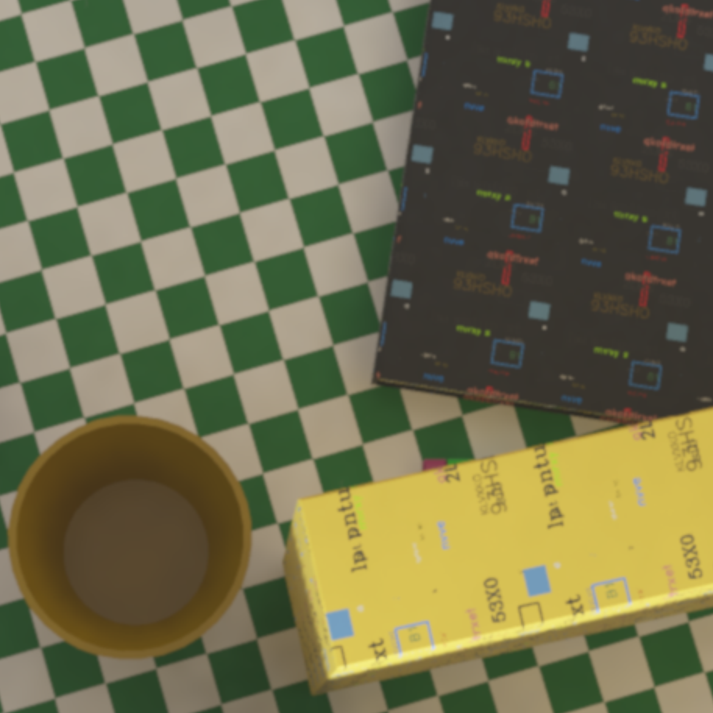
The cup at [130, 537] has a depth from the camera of 1270 millimetres.
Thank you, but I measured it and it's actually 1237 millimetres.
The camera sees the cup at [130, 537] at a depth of 1237 millimetres.
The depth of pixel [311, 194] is 1261 millimetres.
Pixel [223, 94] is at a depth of 1265 millimetres.
